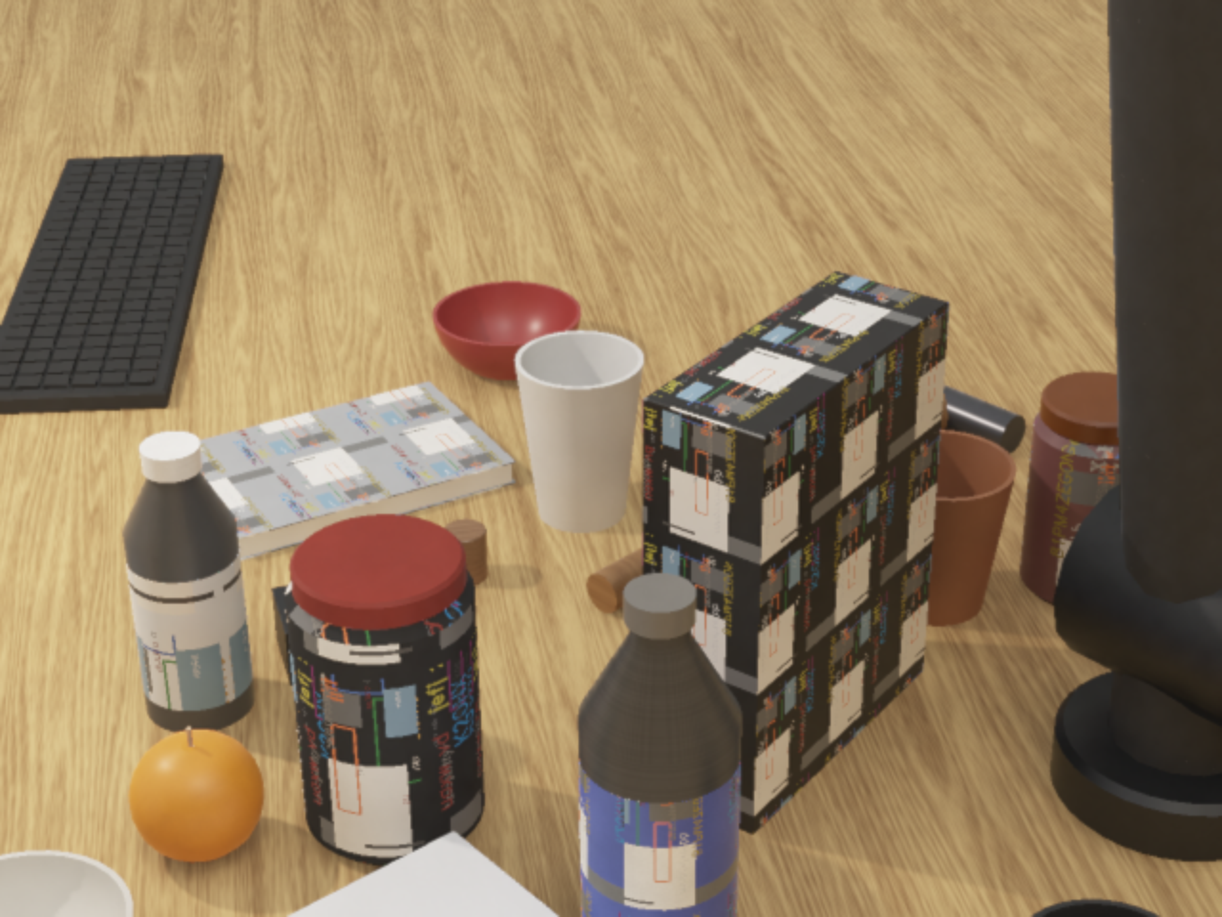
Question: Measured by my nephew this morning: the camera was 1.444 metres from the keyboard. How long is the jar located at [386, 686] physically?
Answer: 0.148 metres

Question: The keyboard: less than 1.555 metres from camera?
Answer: yes

